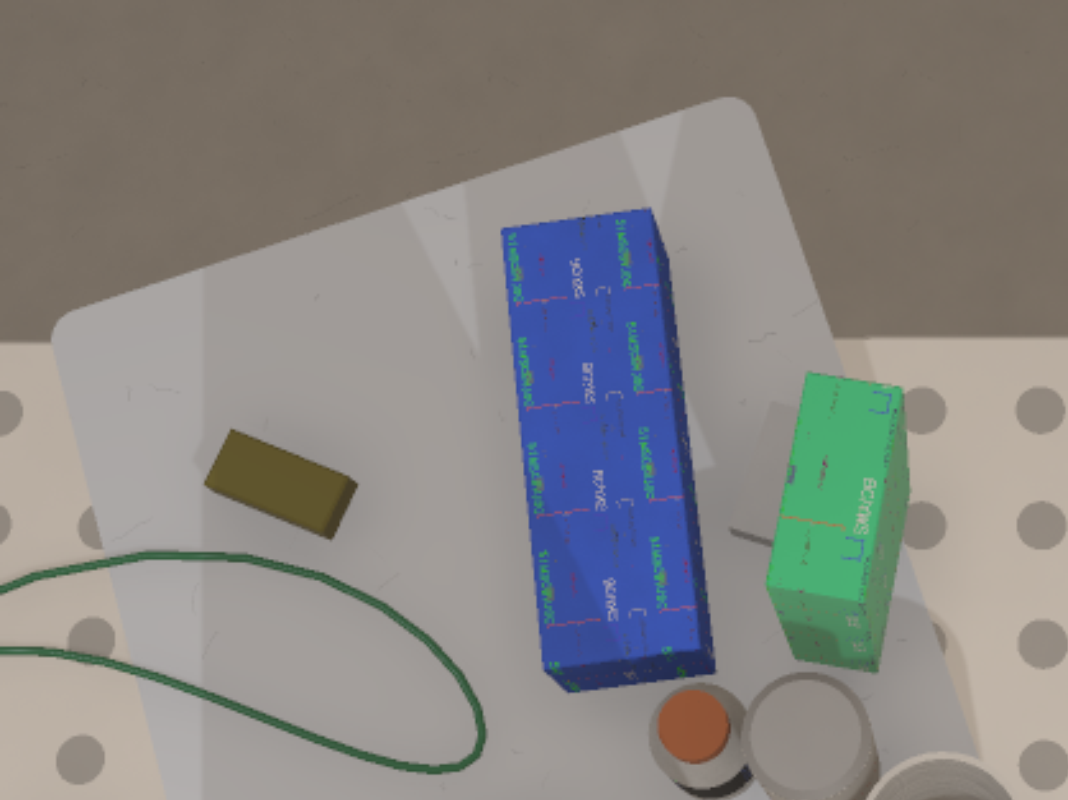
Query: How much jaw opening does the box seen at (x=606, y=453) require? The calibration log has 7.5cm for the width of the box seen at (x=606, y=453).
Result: 7.5cm
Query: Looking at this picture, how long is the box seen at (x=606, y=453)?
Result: 21.6cm
